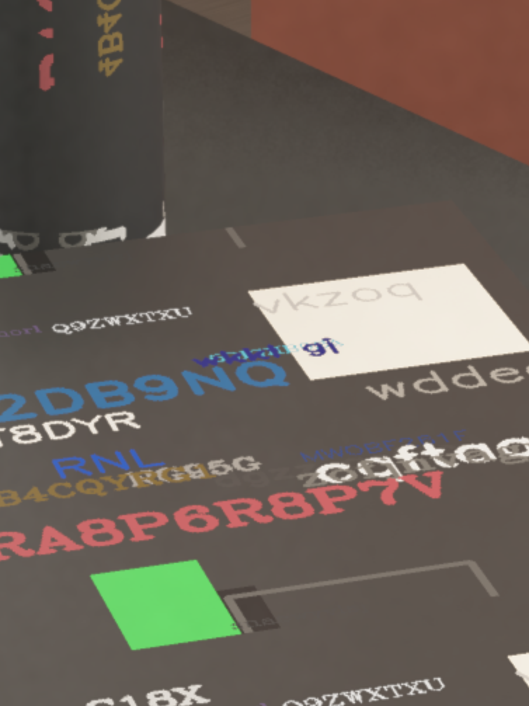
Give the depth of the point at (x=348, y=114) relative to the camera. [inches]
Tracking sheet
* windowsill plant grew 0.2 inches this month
I'd estimate 43 inches.

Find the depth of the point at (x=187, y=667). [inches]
That's 31.1 inches.

